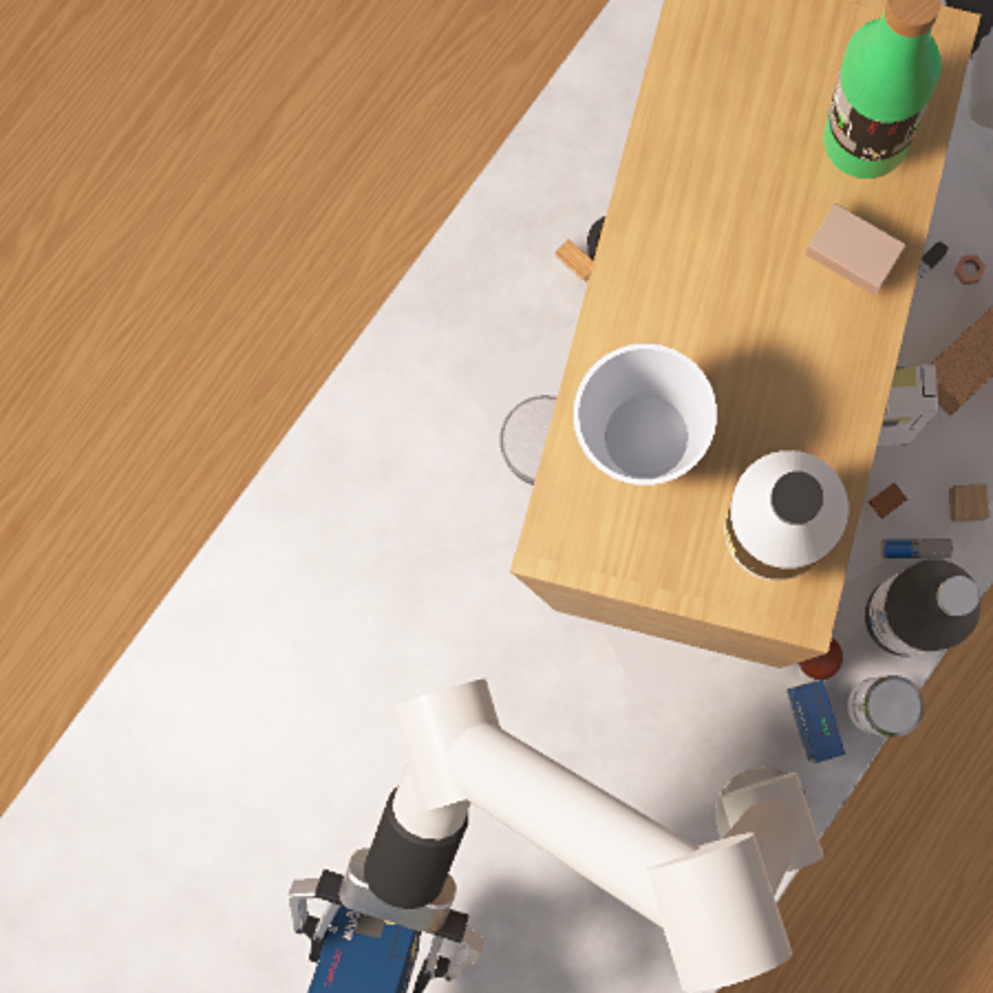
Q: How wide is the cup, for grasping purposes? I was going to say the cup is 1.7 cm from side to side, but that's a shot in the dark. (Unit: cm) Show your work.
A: Depth: about 106.3 cm
Edge pixels: (574, 414), (716, 414)
Size in the image = 716 - 574 = 142 px
Focal length: about 1680 px
Real size = depth * size in the image / focal length = 106.3 * 142 / 1680 = 9.0 cm
